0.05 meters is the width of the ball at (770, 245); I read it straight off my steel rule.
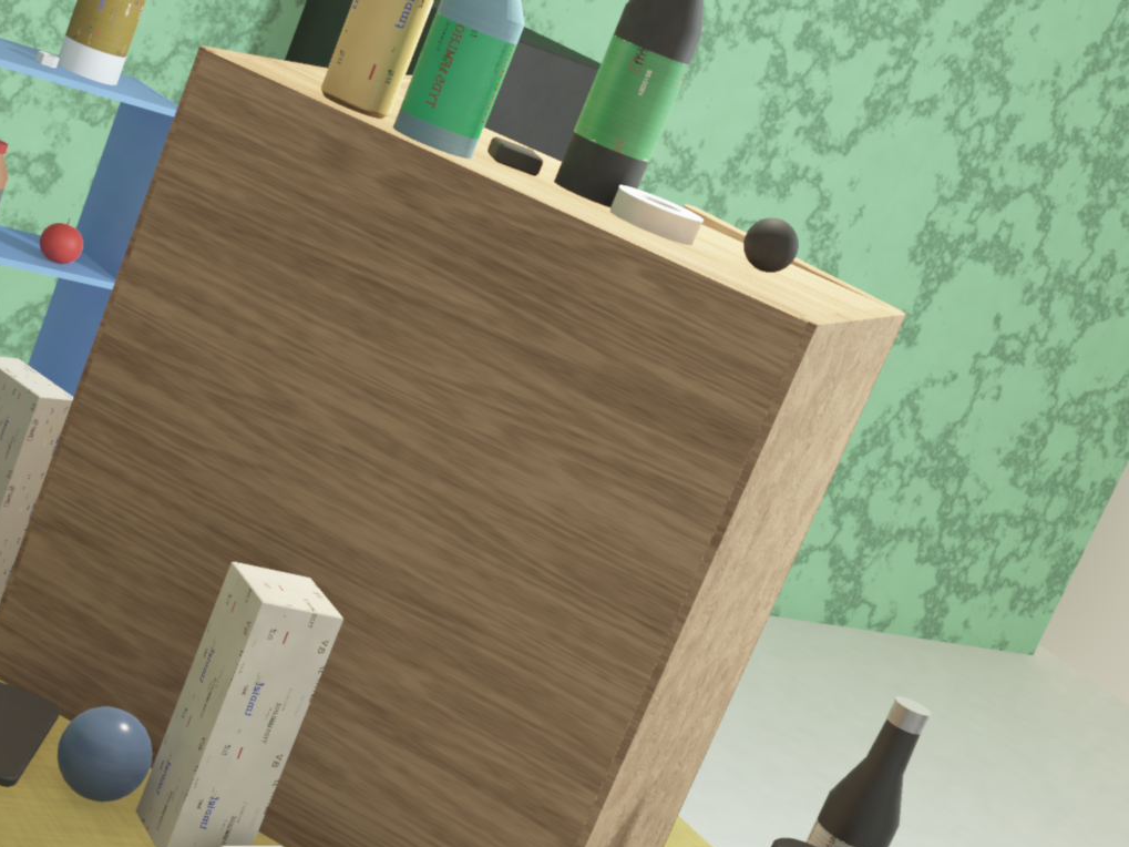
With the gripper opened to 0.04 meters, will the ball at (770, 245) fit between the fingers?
No
